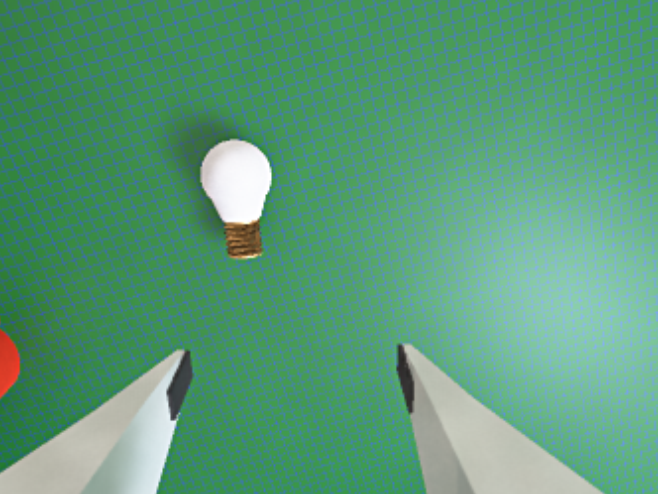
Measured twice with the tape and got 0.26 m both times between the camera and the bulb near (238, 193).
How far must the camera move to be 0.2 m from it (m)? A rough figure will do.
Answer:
That would be 0.06 m.
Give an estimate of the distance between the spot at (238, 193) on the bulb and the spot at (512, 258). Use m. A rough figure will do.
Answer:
It comes to 0.18 m.
